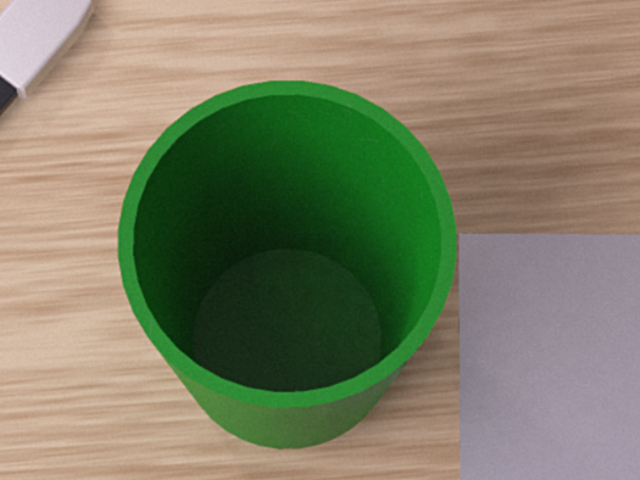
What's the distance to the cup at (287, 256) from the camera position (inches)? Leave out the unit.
33.9

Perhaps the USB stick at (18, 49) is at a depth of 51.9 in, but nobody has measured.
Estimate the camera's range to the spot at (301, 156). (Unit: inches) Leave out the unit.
32.1

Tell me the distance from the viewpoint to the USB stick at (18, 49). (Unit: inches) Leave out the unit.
34.2

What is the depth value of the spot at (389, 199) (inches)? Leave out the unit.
31.9

